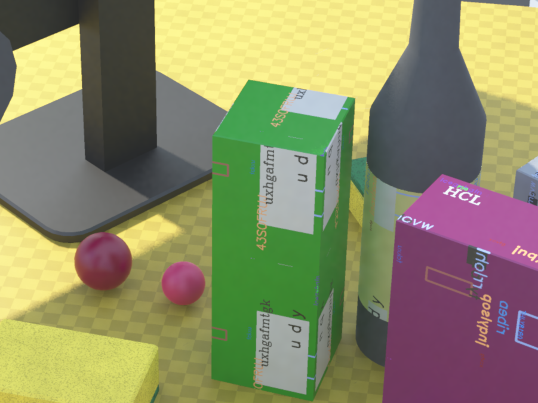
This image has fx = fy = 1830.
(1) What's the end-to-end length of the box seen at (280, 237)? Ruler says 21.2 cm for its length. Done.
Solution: 21.2 cm end to end.
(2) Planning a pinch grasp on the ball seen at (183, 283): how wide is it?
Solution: 3.1 cm
